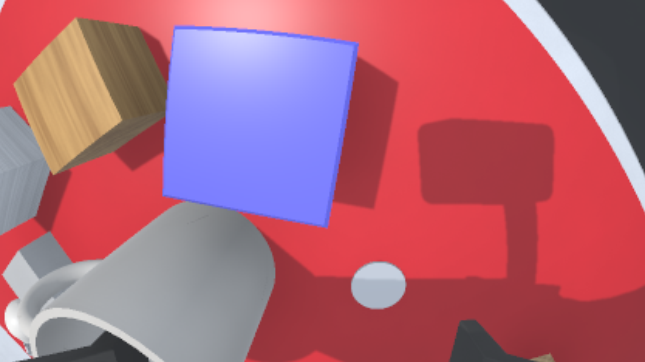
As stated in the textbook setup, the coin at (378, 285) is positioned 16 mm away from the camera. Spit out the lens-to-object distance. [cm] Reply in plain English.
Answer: 16 mm can't be right. It looks like about 16.3 centimeters.
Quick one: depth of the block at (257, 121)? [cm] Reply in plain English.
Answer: The depth is 9.7 centimeters.
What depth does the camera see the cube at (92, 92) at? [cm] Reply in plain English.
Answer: The depth is 10.7 centimeters.
